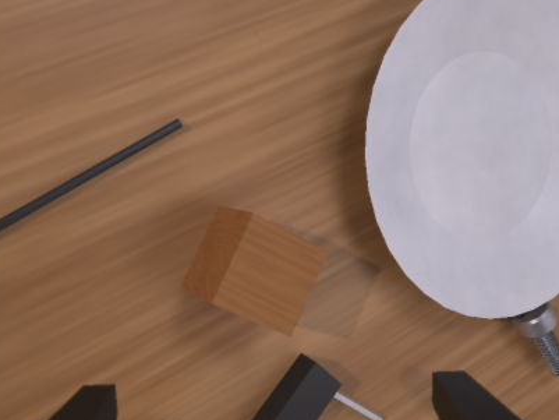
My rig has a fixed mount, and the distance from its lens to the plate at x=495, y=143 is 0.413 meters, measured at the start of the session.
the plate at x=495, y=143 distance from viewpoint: 0.413 meters
